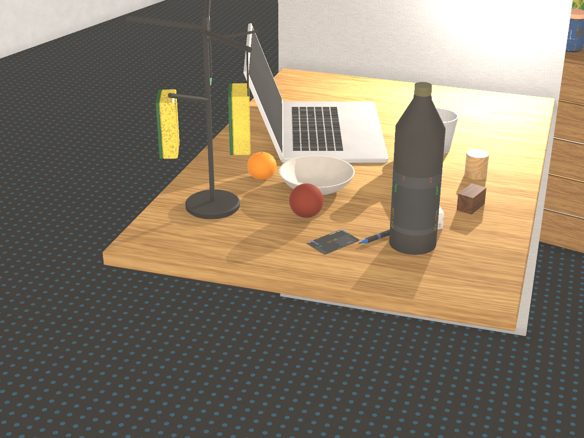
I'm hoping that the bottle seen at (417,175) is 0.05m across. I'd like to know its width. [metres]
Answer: Around 0.08m, I'd say.
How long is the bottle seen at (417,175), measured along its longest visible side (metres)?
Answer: Somewhere around 0.32m.
